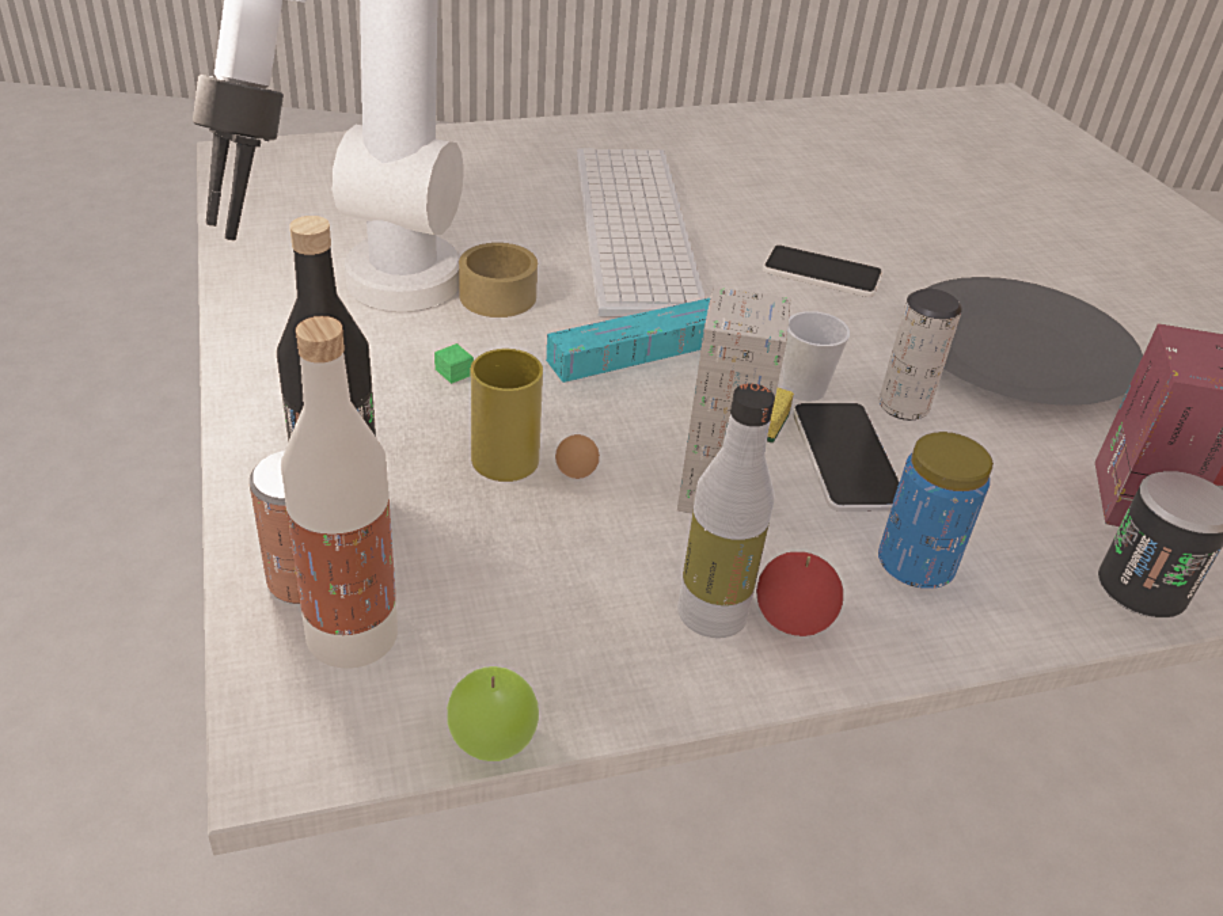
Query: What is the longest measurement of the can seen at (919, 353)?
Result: Looks like 5 in.
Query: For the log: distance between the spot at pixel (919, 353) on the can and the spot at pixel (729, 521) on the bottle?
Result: Straight line: 15 in.
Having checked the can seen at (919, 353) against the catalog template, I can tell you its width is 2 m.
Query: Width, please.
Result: That 2 m doesn't fit this picture. I'd estimate 2 in.
